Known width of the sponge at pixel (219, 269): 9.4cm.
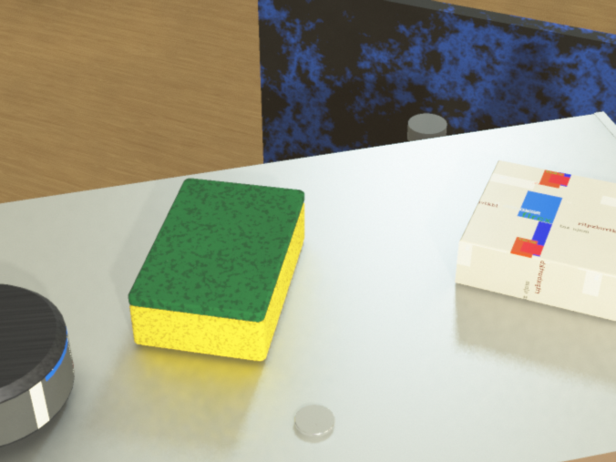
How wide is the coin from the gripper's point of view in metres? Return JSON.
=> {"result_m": 0.023}
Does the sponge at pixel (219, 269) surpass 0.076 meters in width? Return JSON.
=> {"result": true}
